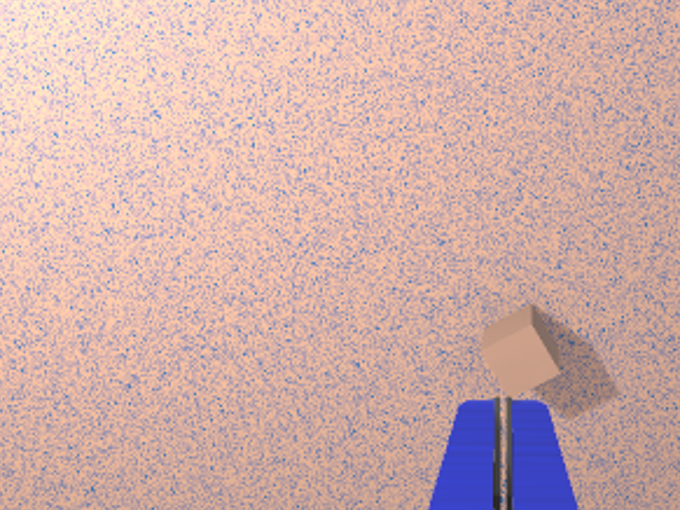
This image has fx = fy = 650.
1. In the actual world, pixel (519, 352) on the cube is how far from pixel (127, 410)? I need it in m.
0.309 meters
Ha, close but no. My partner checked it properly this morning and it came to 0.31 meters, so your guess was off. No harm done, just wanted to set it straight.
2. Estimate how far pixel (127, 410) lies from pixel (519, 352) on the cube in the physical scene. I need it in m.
0.31 meters
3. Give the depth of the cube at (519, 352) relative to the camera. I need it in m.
0.42 meters
